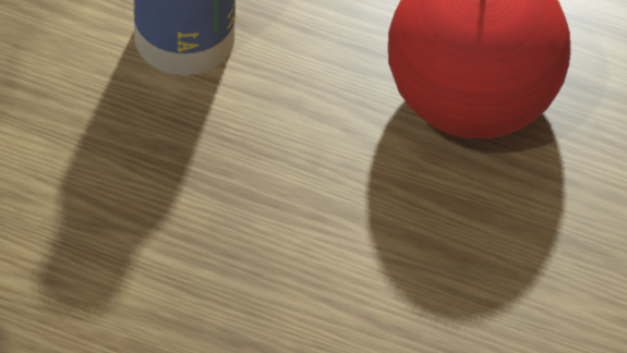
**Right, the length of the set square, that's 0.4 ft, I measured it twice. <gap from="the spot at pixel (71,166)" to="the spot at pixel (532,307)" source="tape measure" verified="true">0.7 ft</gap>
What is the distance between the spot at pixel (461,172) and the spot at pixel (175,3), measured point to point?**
0.5 ft

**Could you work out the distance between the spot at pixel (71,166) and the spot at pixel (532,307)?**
0.7 ft

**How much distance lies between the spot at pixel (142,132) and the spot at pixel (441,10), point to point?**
It comes to 0.5 ft.

